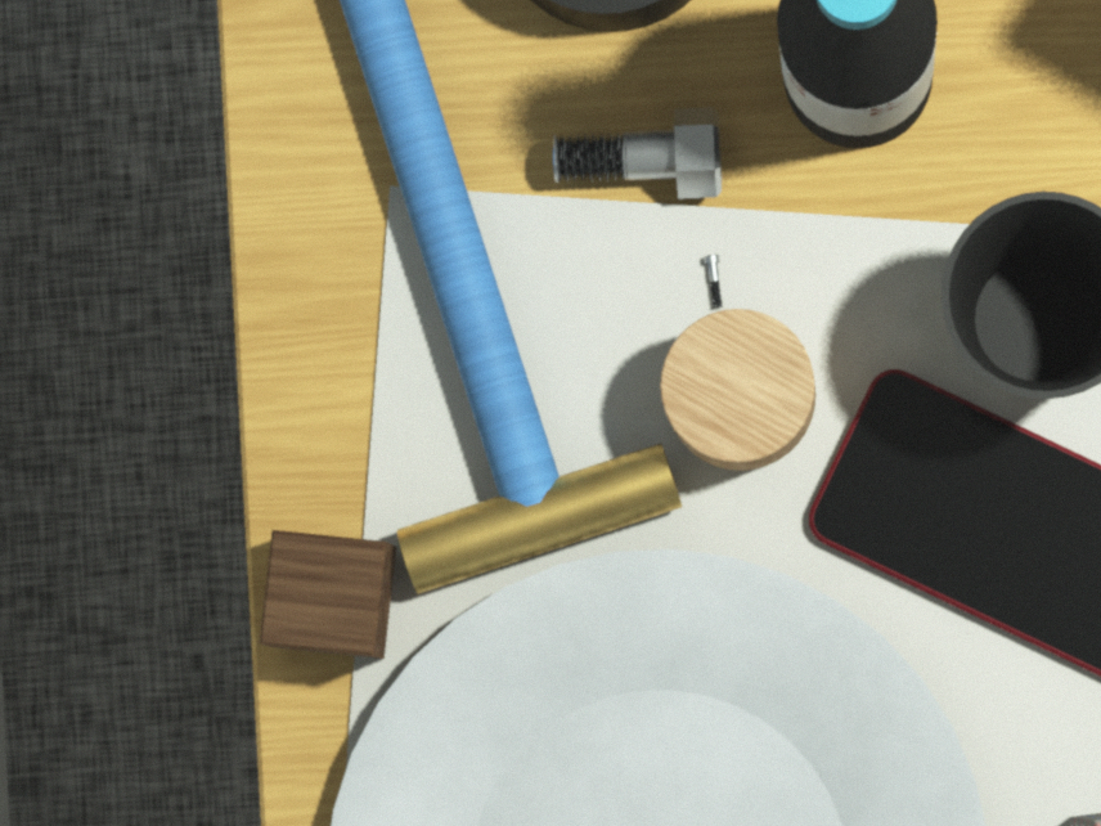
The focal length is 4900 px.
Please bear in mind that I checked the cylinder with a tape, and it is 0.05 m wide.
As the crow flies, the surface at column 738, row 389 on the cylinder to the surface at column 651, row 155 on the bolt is 0.09 m.
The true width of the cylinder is 0.05 m.
